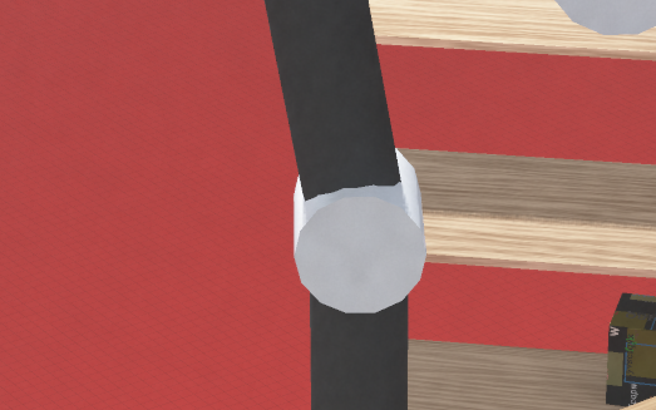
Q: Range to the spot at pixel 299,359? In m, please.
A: 3.5 m.
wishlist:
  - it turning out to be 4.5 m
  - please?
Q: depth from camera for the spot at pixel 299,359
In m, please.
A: 3.5 m.
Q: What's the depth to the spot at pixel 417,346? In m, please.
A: 2.69 m.
